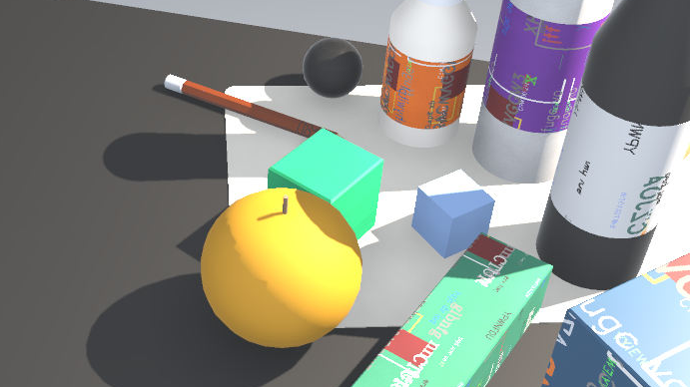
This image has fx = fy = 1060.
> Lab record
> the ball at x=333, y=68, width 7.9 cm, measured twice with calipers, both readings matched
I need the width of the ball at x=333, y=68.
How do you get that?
Physical span = 7.9 cm (as stated)
There's nothing to calculate: the width is 7.9 cm.
